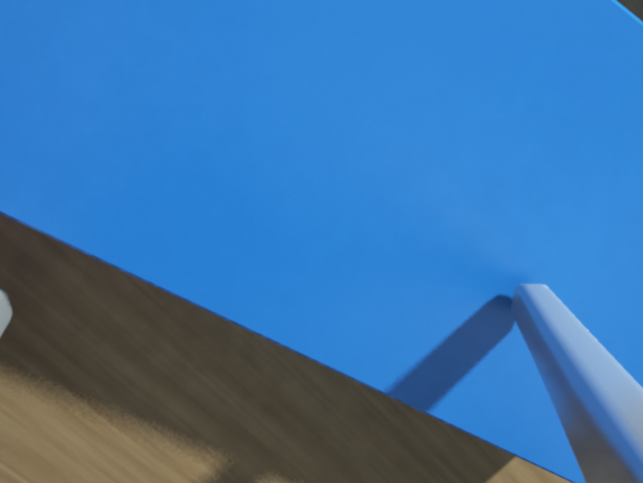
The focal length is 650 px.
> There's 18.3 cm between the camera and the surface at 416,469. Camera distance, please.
18.3 cm
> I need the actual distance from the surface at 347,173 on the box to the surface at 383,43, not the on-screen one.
about 2.5 cm
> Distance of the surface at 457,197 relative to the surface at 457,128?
about 1.4 cm
